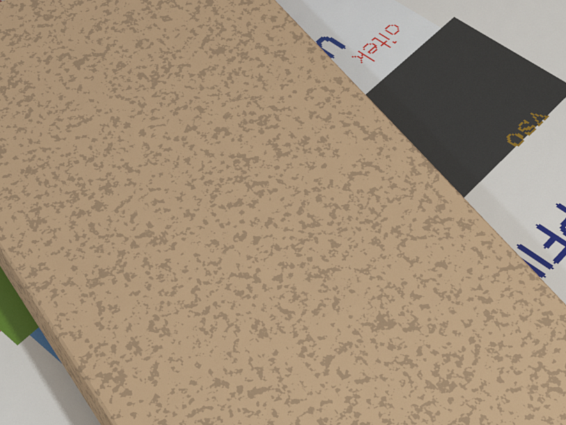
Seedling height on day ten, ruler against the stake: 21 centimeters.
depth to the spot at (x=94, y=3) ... 39.4 centimeters
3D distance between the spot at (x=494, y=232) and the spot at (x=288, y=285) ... 6 centimeters
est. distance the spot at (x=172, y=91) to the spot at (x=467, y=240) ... 10.2 centimeters
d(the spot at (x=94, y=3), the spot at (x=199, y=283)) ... 11.6 centimeters
